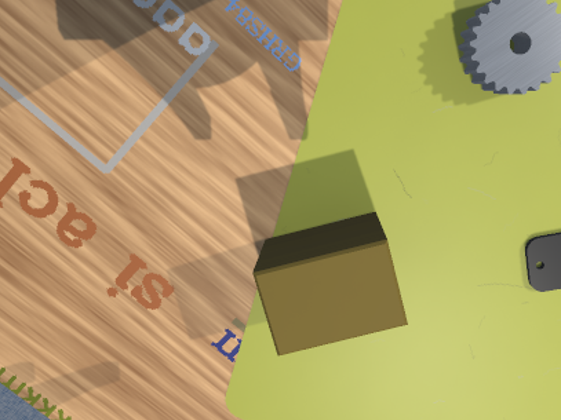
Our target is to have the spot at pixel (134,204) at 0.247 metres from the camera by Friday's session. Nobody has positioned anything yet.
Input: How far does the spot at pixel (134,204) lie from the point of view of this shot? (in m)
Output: Approx. 0.249 metres
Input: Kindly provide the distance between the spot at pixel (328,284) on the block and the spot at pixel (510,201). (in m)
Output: Approx. 0.102 metres
